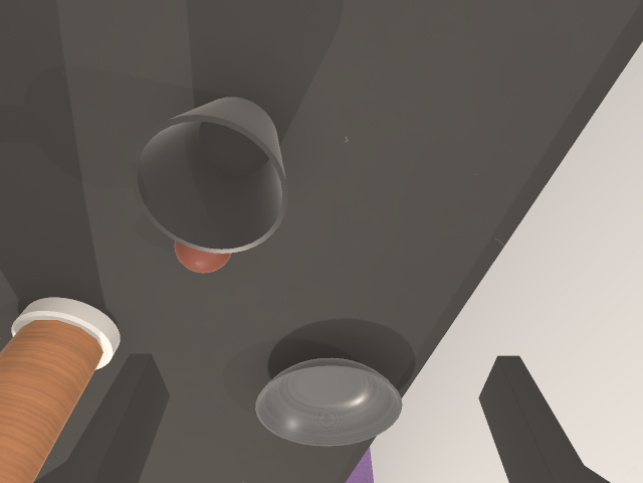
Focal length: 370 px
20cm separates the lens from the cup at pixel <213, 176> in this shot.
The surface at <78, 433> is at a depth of 38cm.
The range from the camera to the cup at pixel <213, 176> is 20cm.
